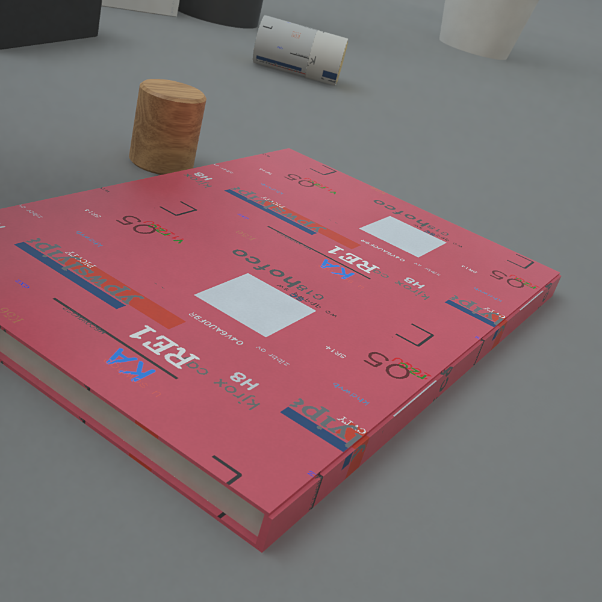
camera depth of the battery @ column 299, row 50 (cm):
55
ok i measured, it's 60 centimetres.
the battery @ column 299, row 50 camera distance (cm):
60
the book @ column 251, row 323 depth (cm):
25
